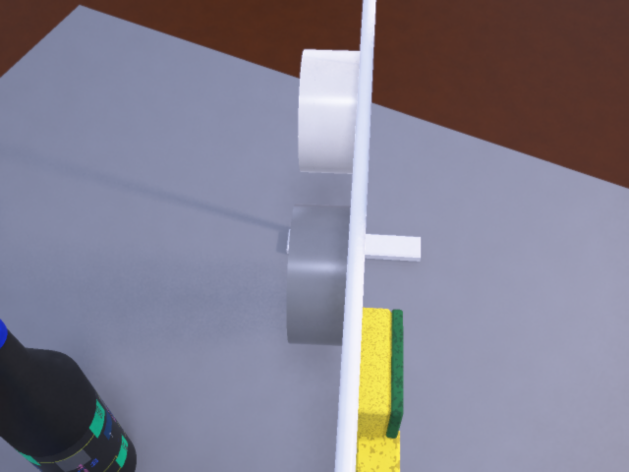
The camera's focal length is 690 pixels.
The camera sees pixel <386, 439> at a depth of 36.4cm.
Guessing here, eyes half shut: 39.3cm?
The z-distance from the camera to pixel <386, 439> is 36.4cm.
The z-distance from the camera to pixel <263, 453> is 69.7cm.
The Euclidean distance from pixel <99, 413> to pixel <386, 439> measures 30.9cm.
